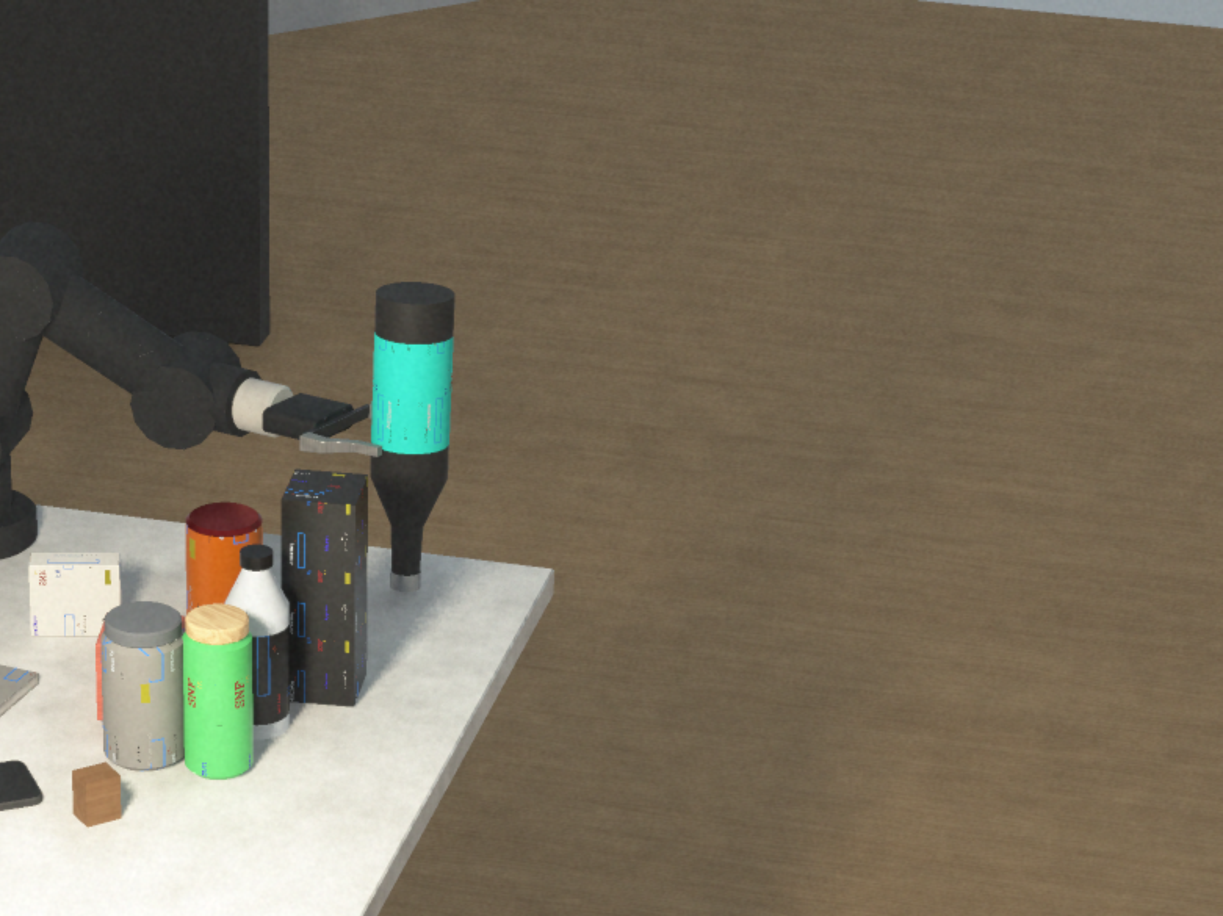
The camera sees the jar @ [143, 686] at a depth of 3.59 m.
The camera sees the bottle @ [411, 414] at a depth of 3.87 m.
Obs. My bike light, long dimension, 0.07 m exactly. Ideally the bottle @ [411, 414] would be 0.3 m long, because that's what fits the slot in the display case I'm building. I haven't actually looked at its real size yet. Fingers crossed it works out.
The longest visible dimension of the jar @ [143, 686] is 0.15 m.
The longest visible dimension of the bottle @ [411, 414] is 0.31 m.
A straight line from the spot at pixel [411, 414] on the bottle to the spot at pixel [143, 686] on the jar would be 0.44 m long.
